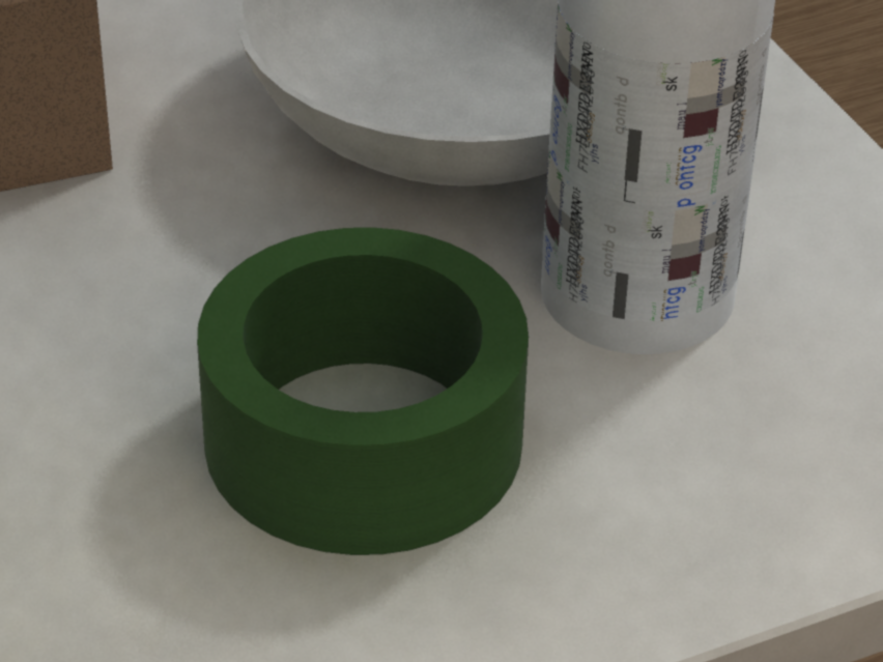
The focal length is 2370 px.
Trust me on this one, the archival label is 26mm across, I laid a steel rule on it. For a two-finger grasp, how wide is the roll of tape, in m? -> Probably around 0.102 m.
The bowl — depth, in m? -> Close to 0.927 m.
